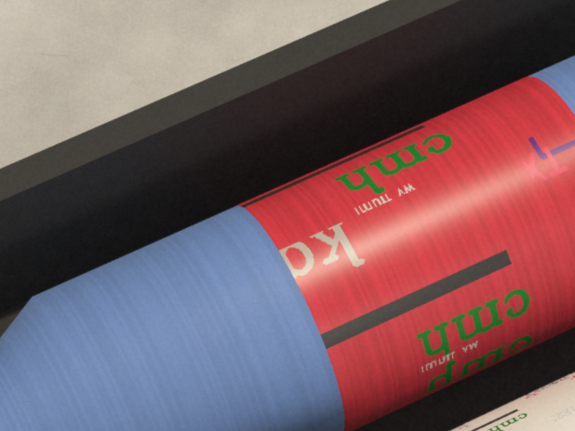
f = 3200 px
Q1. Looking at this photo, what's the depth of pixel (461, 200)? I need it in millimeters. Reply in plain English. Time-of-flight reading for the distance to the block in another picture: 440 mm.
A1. Approximately 1087 millimeters.

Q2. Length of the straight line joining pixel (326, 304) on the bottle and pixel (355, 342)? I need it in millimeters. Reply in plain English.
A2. That's roughly 17 millimeters.

